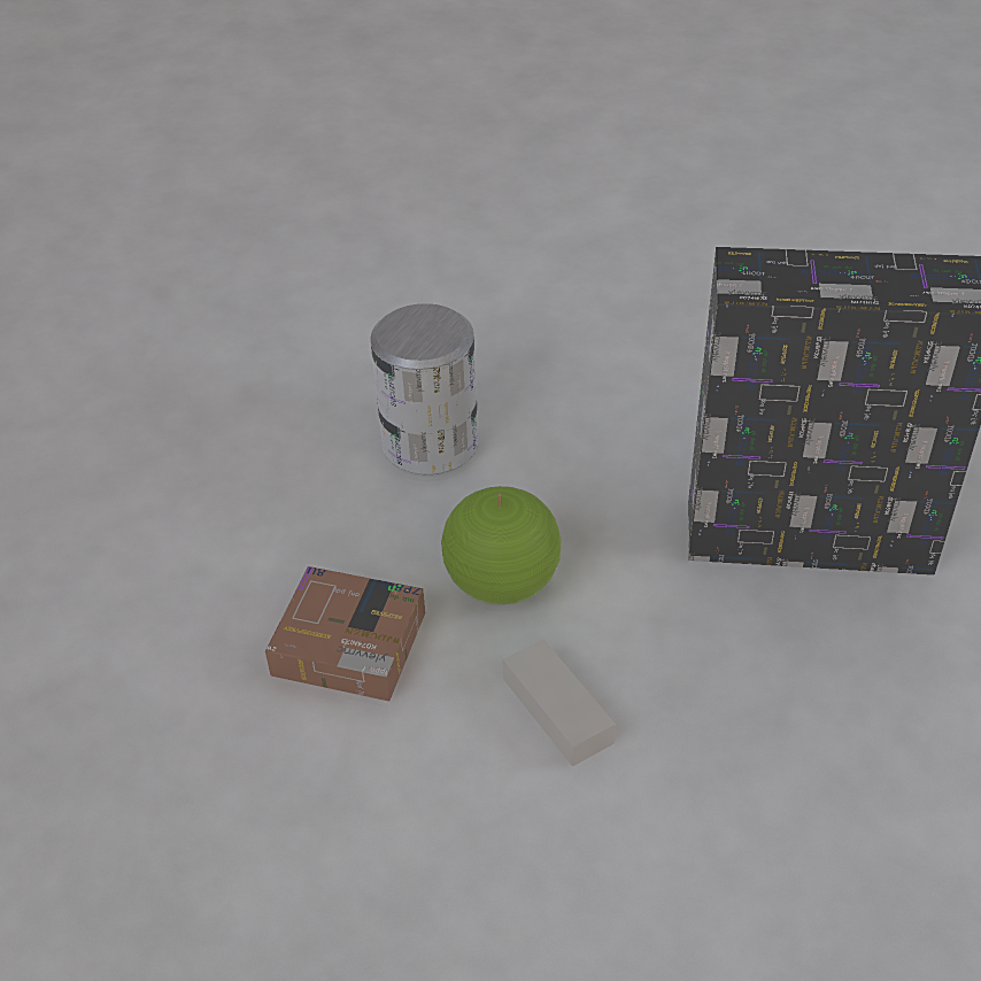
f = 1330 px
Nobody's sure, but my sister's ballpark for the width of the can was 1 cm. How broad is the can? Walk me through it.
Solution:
Distance from the camera ≈ 95.9 cm
Opposite edges: (377, 394), (476, 384)
Apparent span = √((476 − 377)² + (394 − 384)²) = 100 px
Actual span = distance from the camera × apparent span / focal length = 95.9 × 100 / 1330 = 7.2 cm
